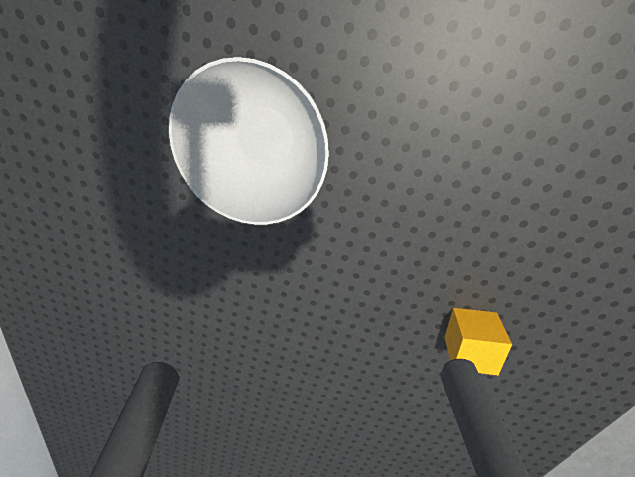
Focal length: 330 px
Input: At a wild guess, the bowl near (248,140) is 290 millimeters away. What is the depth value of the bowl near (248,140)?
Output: around 400 millimeters
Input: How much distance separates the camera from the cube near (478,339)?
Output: around 432 millimeters
